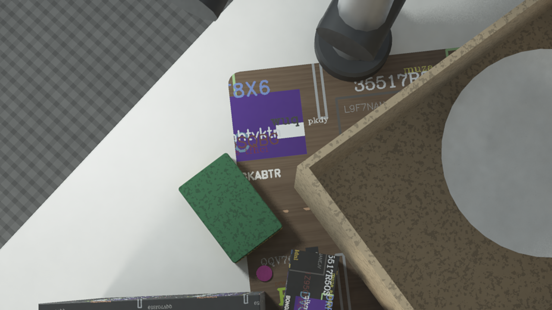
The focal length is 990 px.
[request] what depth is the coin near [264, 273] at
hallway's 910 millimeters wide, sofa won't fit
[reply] around 1169 millimeters
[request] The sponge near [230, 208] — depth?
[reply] around 1151 millimeters
